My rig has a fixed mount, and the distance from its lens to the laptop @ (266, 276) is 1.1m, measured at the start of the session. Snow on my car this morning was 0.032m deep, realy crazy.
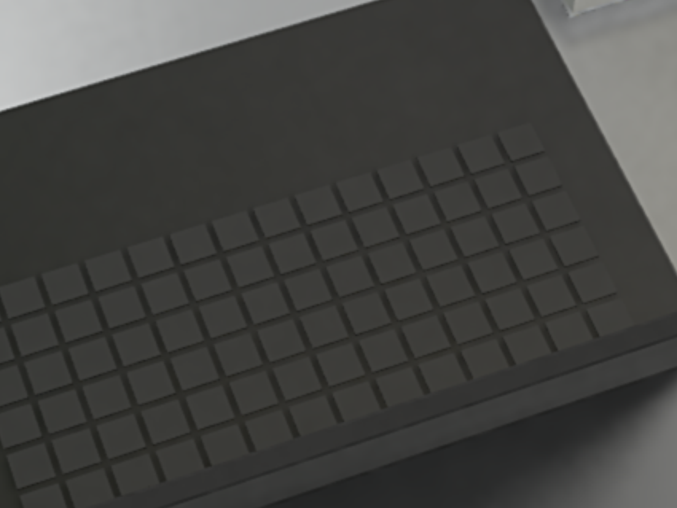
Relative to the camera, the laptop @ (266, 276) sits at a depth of 1.1m.
